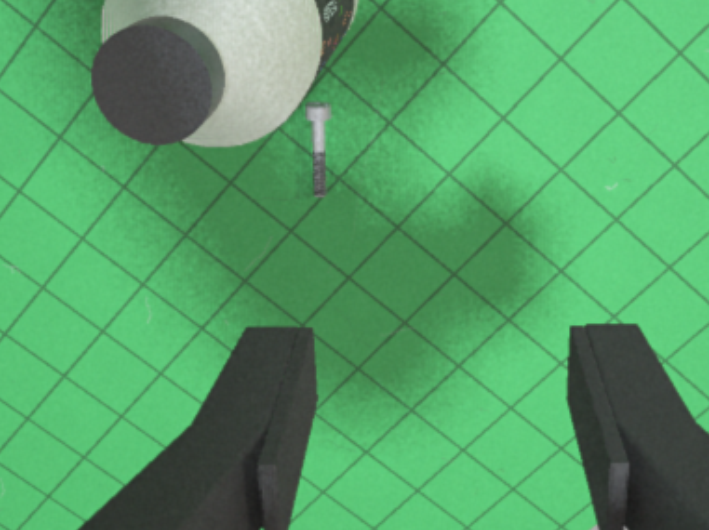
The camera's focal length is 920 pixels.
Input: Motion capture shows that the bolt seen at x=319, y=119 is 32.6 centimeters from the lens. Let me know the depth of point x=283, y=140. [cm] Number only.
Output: 34.1
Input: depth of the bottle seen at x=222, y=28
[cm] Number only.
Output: 20.4
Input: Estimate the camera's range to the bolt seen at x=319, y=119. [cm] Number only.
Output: 32.6
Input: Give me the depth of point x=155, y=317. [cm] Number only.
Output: 38
